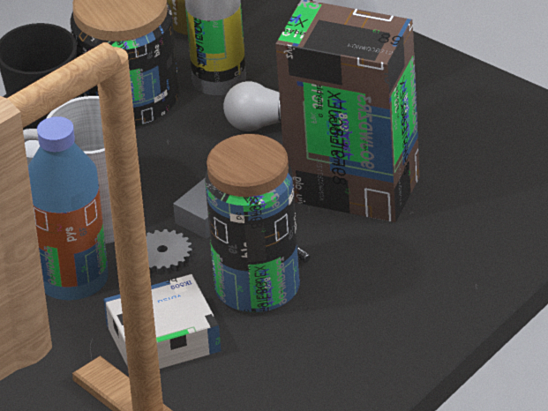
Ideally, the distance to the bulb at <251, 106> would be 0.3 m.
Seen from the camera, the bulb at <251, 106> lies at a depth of 3.72 m.
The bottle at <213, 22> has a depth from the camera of 3.73 m.
